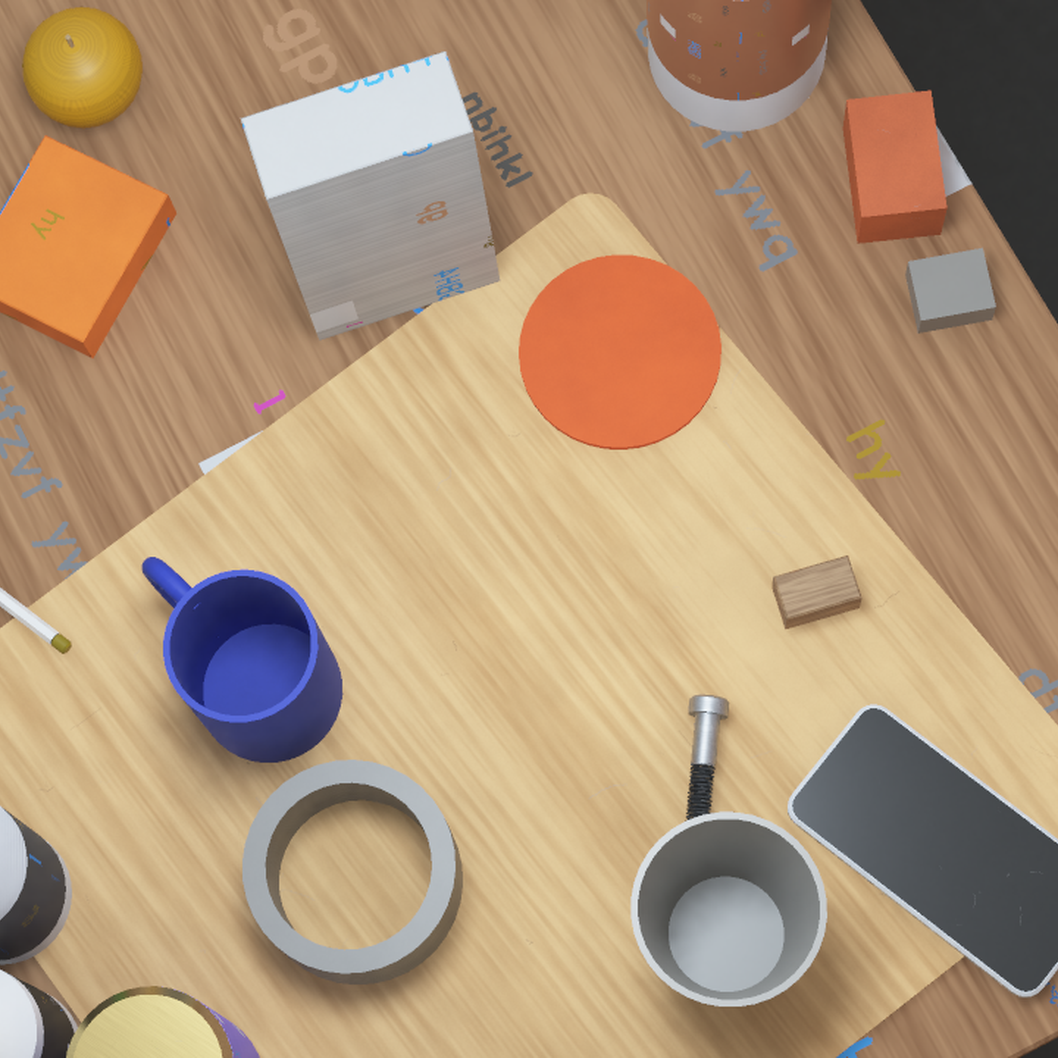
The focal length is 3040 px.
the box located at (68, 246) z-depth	1.5m
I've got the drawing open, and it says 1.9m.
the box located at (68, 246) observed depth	1.9m
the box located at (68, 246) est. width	0.1m
